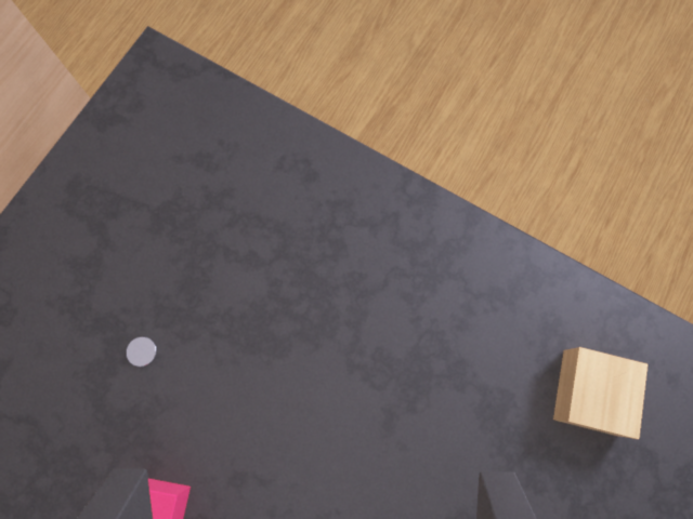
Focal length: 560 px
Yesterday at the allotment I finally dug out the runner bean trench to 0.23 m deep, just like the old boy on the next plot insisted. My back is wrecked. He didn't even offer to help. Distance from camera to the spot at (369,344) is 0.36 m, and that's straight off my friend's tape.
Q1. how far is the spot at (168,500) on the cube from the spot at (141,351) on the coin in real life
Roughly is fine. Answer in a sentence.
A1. The straight-line distance between the spot at (141,351) on the coin and the spot at (168,500) on the cube is 0.09 m.

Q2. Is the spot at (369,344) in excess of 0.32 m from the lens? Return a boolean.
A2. true

